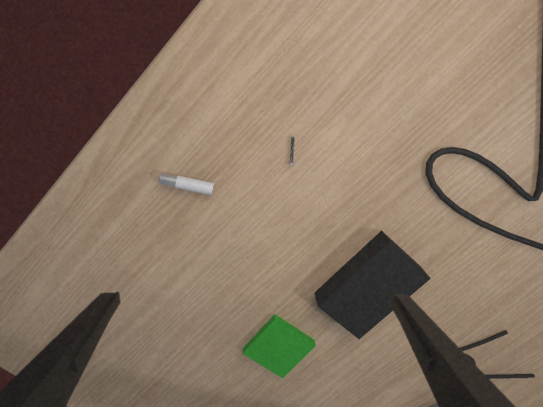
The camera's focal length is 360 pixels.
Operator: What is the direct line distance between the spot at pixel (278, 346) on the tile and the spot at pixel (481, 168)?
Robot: 24.8 cm
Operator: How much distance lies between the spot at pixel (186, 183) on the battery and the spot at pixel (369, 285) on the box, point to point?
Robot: 18.1 cm
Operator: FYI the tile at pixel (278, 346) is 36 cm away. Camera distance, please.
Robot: 36 cm
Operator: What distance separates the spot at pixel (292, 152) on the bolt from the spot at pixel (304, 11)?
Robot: 10.6 cm
